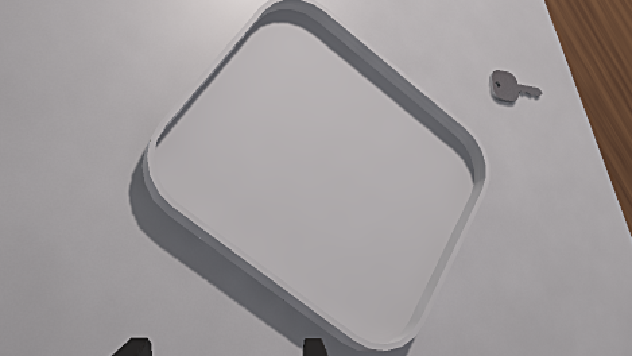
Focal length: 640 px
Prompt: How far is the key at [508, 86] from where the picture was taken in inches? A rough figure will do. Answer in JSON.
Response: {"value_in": 16}

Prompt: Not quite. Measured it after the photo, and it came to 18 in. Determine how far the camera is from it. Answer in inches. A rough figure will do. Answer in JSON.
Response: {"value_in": 18}

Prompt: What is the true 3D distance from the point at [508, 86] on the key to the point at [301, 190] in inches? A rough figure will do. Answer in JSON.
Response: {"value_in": 7}

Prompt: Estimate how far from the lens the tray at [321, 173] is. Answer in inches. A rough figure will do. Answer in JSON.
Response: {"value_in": 15}

